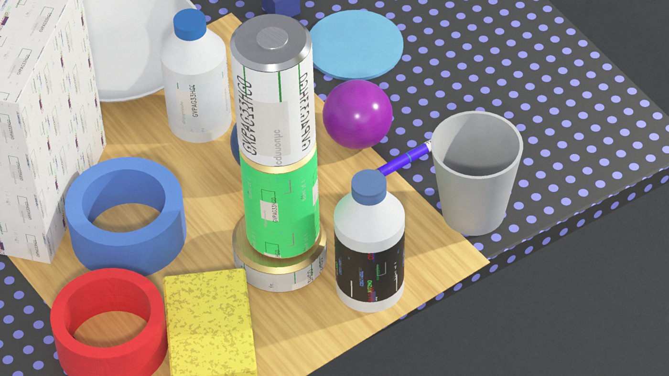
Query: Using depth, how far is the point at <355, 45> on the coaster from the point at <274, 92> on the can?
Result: Approximately 0.4 meters.
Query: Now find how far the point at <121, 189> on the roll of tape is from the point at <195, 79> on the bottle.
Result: The distance is about 0.12 meters.
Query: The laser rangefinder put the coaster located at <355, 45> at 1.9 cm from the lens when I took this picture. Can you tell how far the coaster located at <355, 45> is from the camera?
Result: I think there's been a mix-up: it looks like 1.92 meters, not 1.9 cm.
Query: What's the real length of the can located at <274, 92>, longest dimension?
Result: Approximately 0.13 meters.
